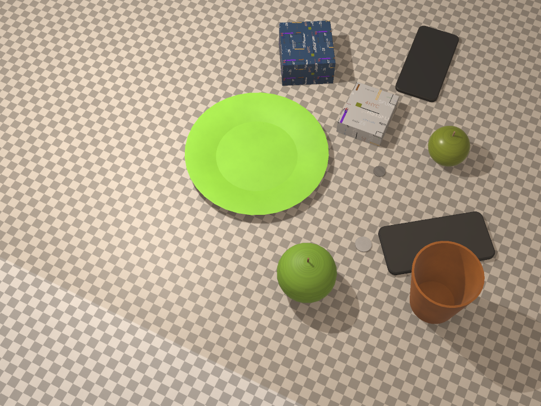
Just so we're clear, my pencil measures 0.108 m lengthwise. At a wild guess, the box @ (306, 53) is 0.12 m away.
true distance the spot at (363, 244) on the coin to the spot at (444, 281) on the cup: 0.124 m
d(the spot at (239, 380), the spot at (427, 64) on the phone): 0.599 m
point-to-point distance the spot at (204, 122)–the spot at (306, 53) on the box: 0.195 m
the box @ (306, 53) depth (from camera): 1.185 m
